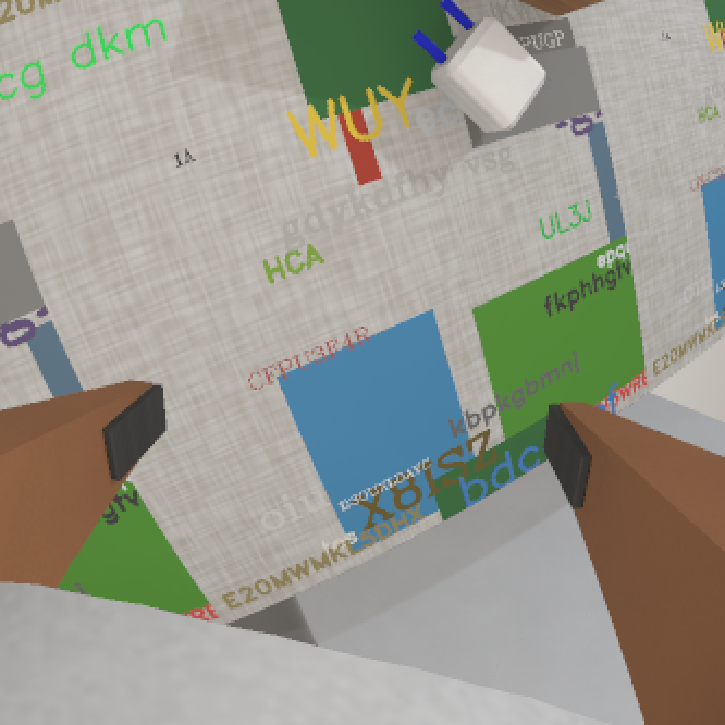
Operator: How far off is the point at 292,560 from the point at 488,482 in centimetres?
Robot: 9.6
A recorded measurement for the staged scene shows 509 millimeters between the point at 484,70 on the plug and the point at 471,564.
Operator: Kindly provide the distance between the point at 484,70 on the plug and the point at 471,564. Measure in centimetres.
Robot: 50.9
